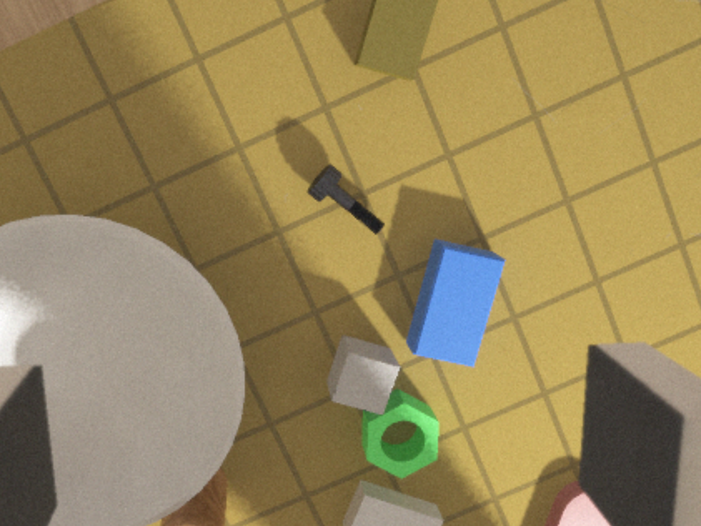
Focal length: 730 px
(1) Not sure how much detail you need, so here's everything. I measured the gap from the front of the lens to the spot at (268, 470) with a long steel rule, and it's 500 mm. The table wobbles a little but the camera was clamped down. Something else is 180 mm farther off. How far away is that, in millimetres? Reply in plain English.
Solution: That comes to 680 mm.
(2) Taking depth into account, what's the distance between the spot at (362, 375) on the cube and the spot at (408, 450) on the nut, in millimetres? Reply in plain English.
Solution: In the real scene, the spot at (362, 375) on the cube and the spot at (408, 450) on the nut are separated by 75 mm, point to point.
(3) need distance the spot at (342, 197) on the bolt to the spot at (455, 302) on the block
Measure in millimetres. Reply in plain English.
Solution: As the crow flies, the spot at (342, 197) on the bolt to the spot at (455, 302) on the block is 97 mm.
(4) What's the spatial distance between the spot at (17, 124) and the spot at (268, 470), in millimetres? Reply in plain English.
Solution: The straight-line distance between the spot at (17, 124) and the spot at (268, 470) is 281 mm.
